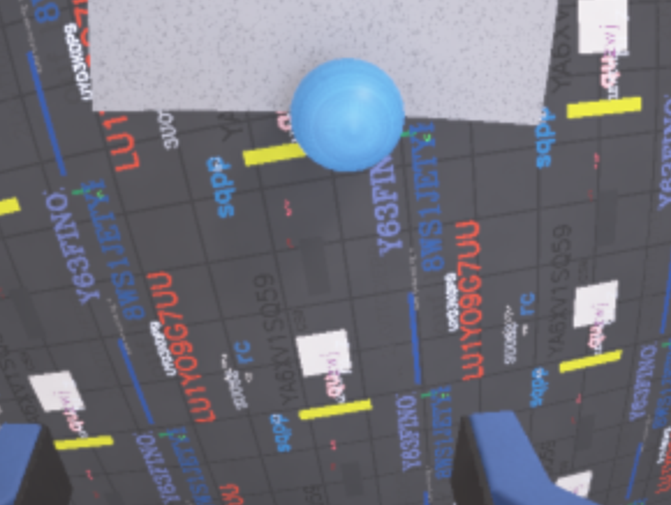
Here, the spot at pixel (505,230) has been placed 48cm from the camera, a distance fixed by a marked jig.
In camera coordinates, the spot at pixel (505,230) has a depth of 48cm.
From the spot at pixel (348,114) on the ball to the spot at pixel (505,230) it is 18cm.
